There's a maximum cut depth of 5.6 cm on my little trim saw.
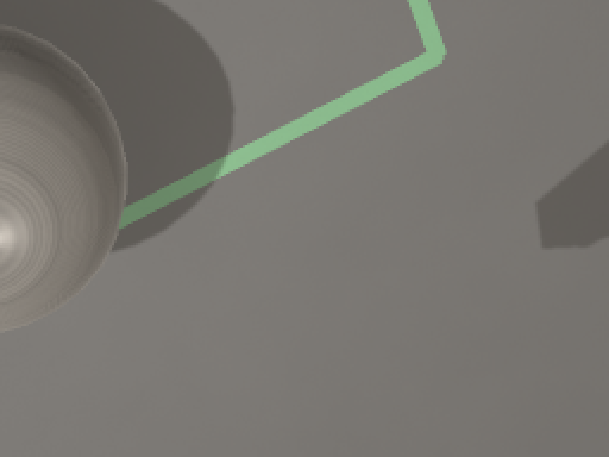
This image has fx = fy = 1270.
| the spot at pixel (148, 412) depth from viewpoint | 29.1 cm. |
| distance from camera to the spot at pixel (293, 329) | 29.2 cm. |
